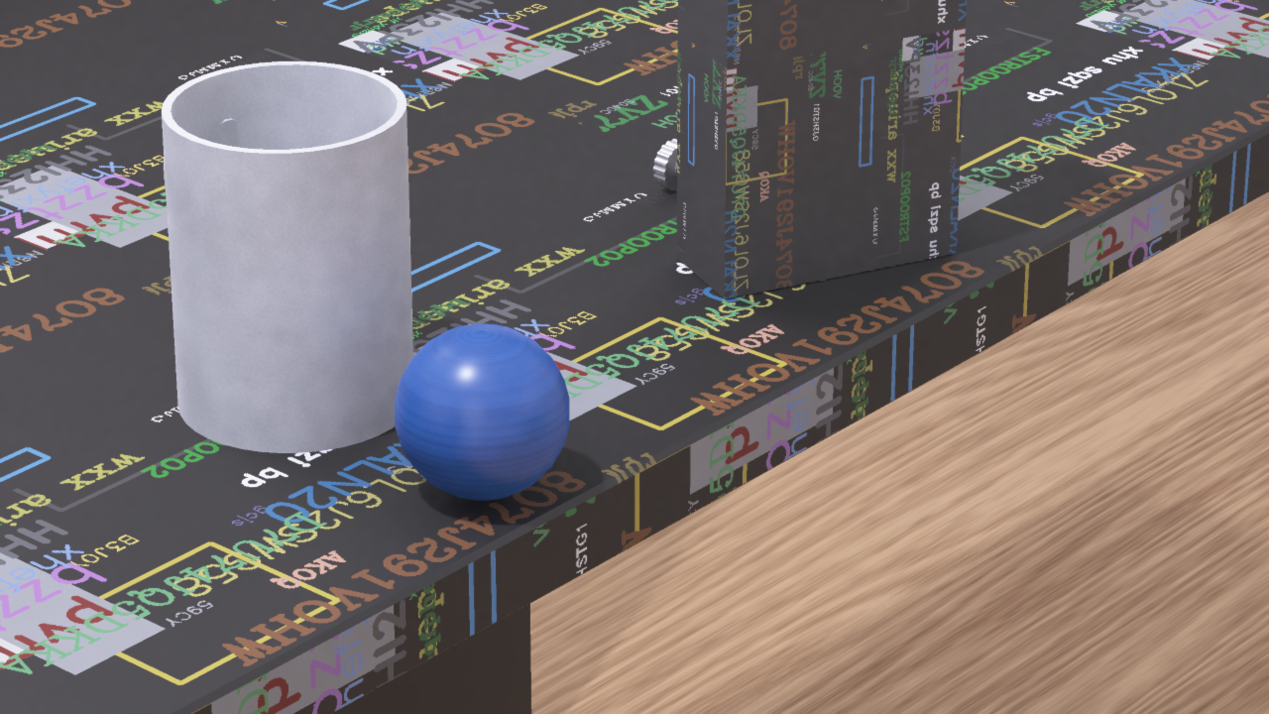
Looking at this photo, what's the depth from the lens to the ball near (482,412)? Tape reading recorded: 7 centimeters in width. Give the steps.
Real size: about 7.0 cm, as given
Edges: (395, 412), (569, 412)
Size in the image = 569 - 395 = 174 px
Focal length: about 3890 px
Depth = focal length * real size / size in the image = 3890 * 7.0 / 174 = 156.5 cm
